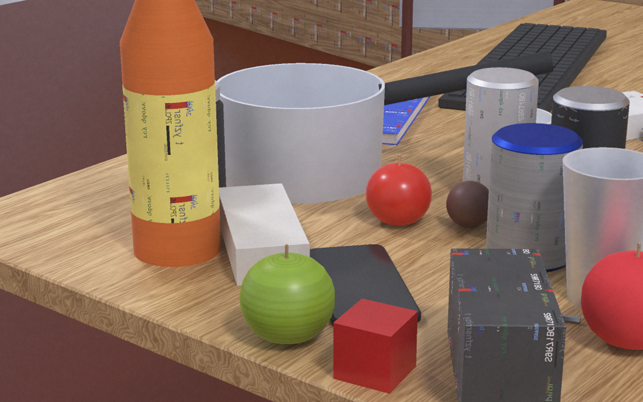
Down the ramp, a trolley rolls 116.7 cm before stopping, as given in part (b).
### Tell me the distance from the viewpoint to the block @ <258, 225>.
100.6 cm

